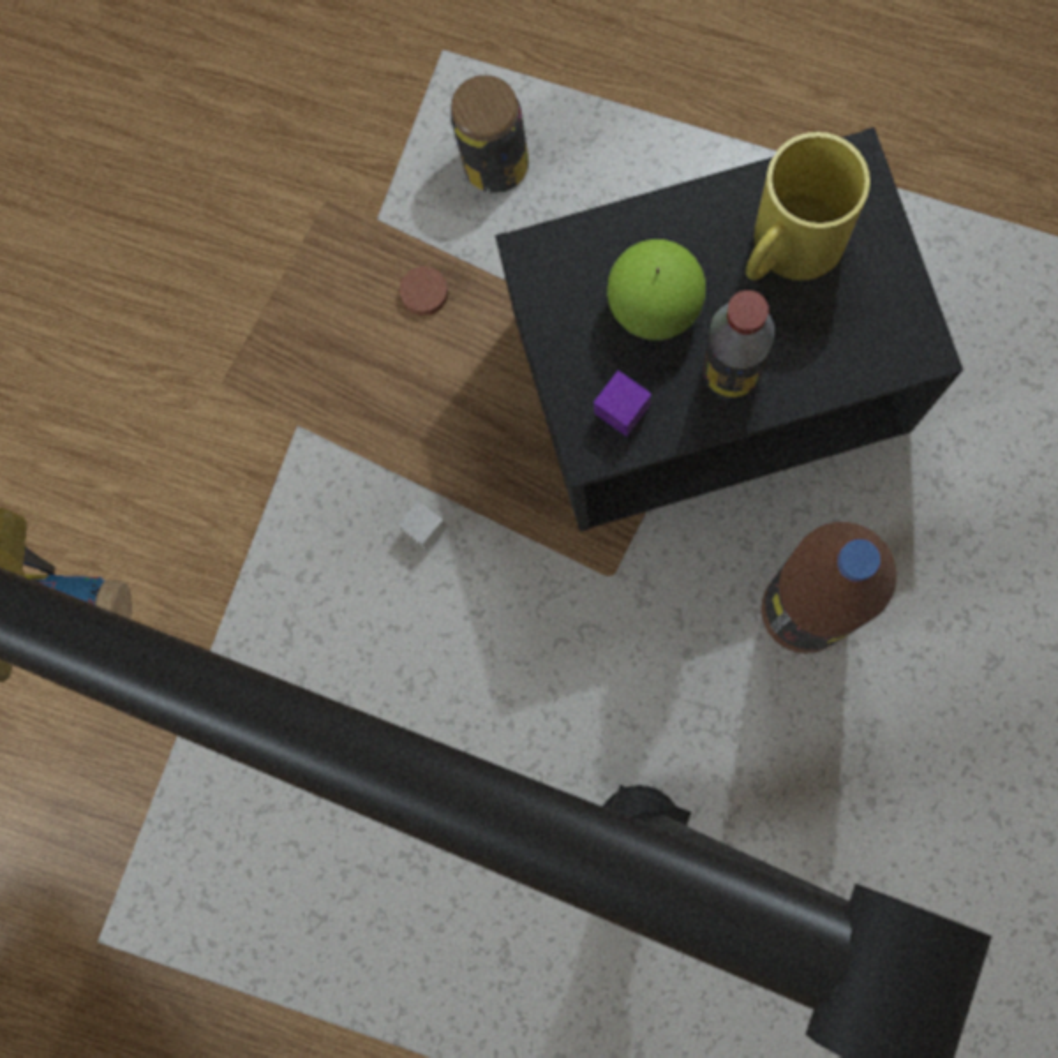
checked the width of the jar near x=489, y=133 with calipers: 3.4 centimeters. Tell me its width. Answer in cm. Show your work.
Actual size = 3.4 cm, as given
So the width is 3.4 cm.
